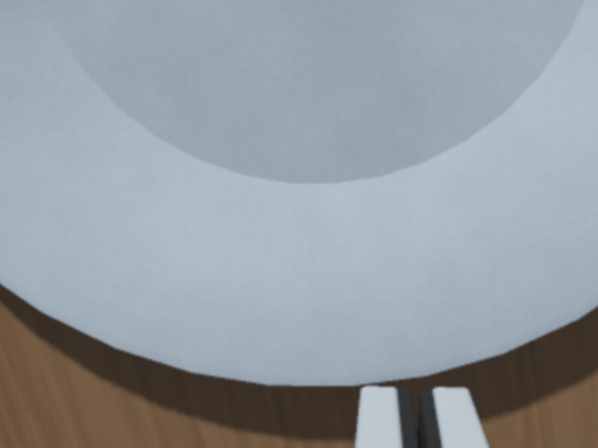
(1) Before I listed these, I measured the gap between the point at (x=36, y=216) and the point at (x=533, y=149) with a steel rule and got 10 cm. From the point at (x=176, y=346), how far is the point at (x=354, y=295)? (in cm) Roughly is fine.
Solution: about 4 cm
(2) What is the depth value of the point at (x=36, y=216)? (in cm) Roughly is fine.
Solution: about 21 cm
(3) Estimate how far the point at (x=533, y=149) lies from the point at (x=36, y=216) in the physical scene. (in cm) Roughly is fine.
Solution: 10 cm
